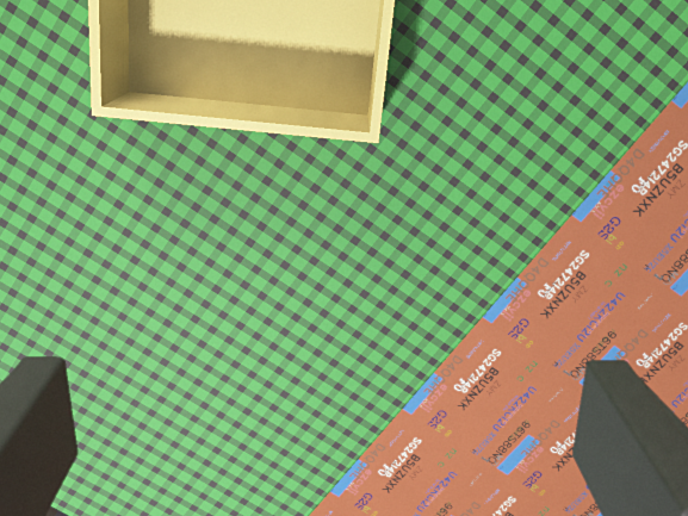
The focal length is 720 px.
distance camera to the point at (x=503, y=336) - 148 cm.
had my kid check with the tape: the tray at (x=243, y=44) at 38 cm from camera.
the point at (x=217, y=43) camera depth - 38 cm.
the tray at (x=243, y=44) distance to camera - 38 cm.
